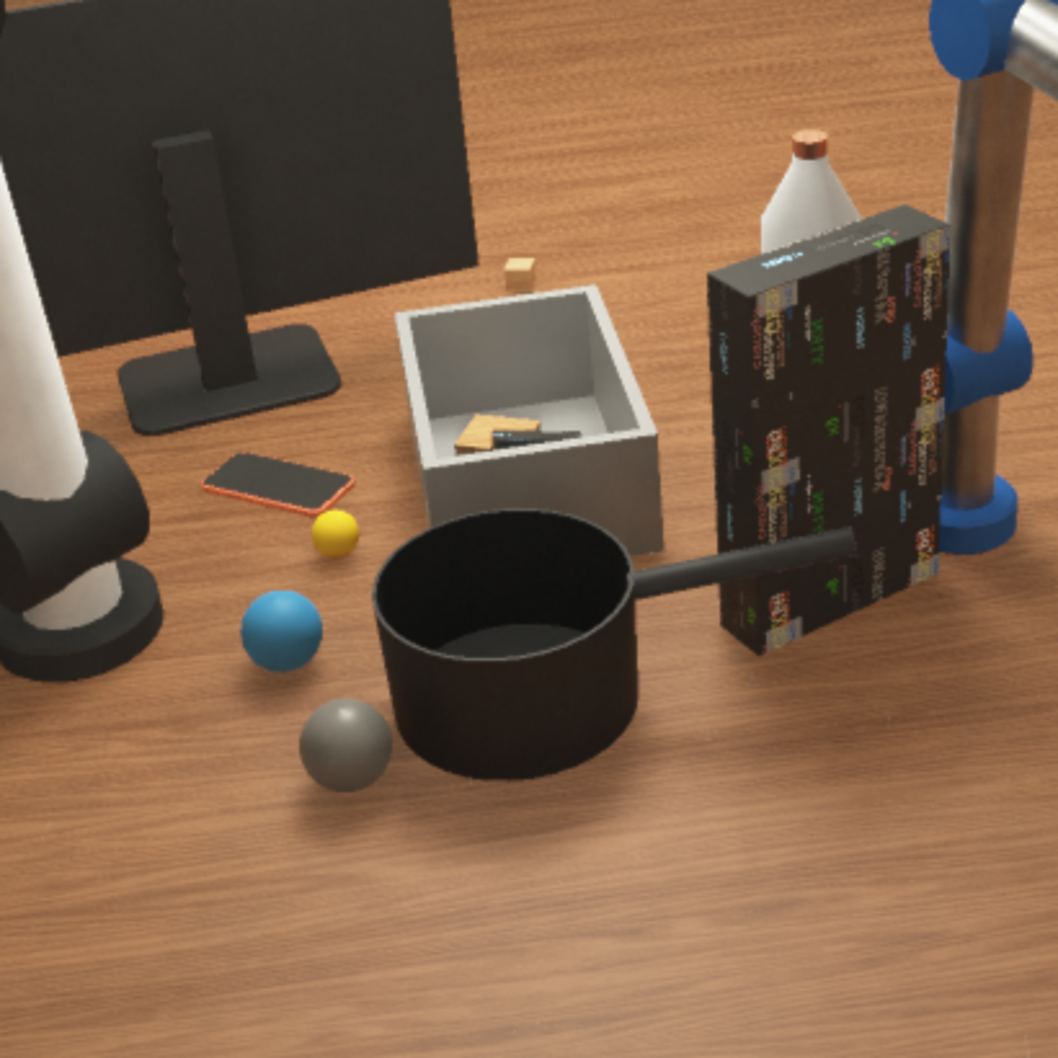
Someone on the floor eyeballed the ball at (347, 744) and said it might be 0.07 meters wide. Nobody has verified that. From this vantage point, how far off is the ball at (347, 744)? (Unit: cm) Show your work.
Actual span: about 6.6 cm
Edges: (300, 745), (390, 745)
Span in the image = 390 - 300 = 90 px
Focal length: about 1820 px
Depth = focal length * actual span / span in the image = 1820 * 6.6 / 90 = 133.5 cm
